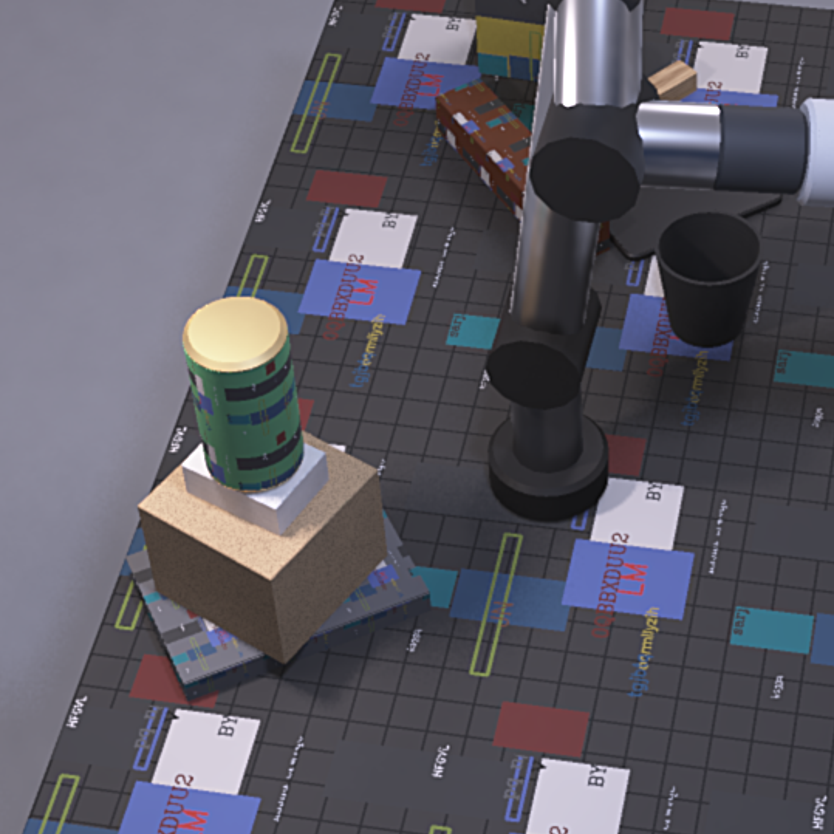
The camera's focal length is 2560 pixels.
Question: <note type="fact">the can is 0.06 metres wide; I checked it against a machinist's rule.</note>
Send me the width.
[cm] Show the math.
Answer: Physical span ≈ 6.0 cm (given)
So the width is 6.0 cm.
